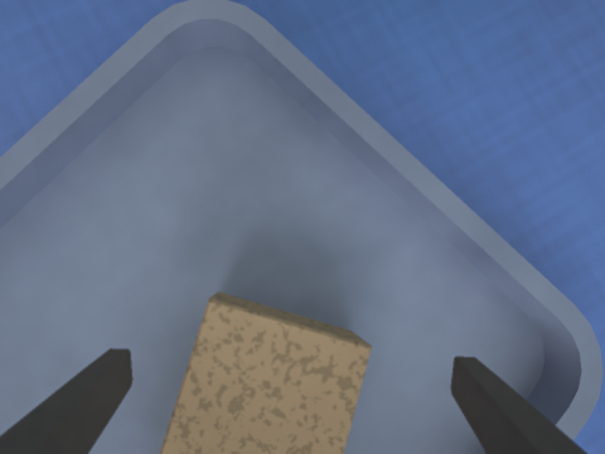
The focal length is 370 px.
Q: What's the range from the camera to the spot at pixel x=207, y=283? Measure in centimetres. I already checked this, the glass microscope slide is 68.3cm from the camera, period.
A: 13.6
